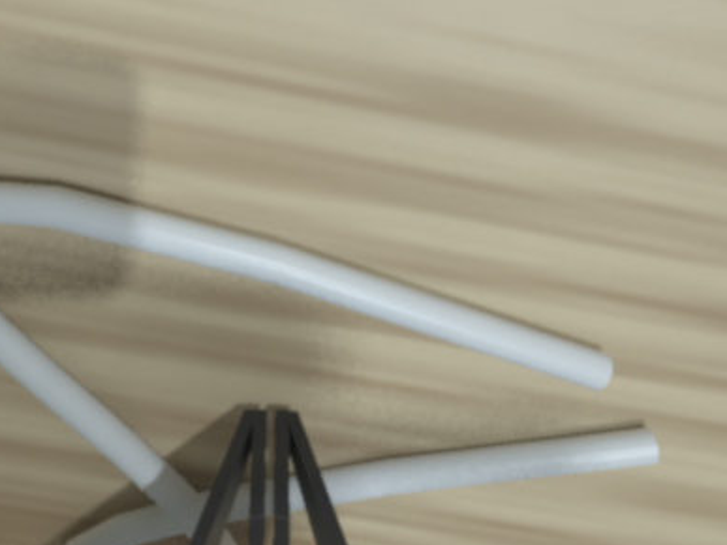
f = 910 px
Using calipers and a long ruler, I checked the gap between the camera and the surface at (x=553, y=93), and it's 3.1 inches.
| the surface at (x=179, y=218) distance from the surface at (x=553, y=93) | 1.4 inches. |
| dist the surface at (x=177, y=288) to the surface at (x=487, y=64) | 1.4 inches. |
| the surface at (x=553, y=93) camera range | 3.1 inches. |
